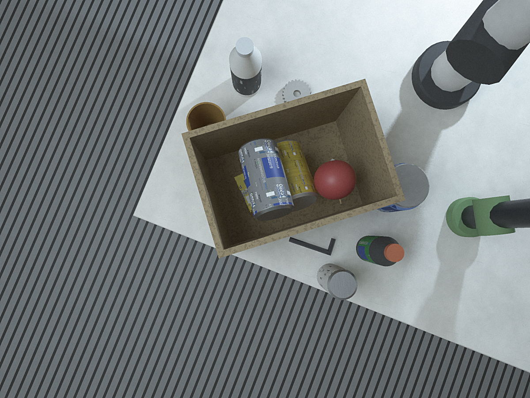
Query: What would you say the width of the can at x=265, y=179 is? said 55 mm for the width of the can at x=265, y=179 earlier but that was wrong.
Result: 64 mm
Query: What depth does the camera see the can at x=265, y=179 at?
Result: 669 mm
